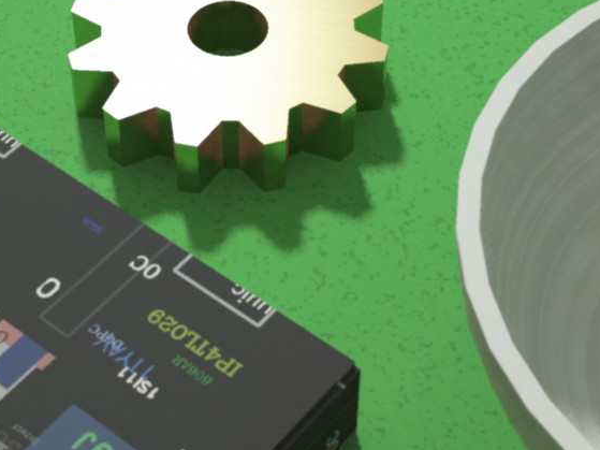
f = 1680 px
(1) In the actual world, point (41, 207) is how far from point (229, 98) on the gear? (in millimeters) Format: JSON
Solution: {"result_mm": 40}
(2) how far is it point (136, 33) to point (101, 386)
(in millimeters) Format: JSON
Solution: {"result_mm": 77}
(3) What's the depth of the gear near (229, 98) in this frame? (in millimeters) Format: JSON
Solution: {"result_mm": 280}
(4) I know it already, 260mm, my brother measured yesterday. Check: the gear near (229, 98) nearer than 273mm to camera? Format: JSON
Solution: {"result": true}
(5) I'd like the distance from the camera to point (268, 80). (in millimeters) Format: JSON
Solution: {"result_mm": 263}
